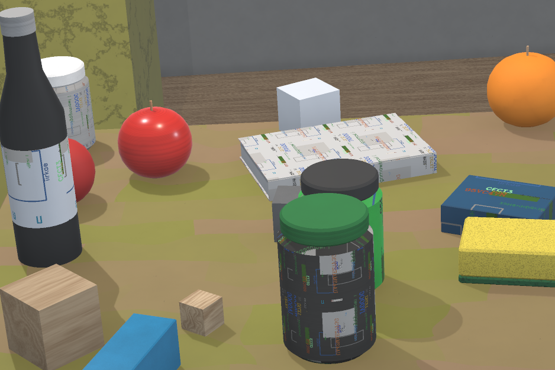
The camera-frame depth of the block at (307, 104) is 1471 mm.
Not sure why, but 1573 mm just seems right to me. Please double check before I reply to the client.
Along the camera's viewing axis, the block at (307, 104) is 1471 mm out.
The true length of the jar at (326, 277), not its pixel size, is 131 mm.
